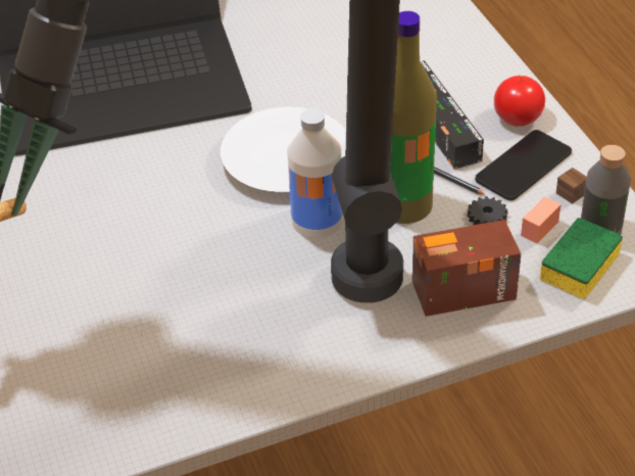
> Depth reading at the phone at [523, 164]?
~6 ft.
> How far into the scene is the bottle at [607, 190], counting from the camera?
~5.4 ft.
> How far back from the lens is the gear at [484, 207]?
~5.8 ft.
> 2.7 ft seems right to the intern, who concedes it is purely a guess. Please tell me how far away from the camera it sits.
~5.8 ft.
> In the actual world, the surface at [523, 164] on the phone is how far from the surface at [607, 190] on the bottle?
~0.6 ft.
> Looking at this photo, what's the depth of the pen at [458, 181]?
~5.9 ft.
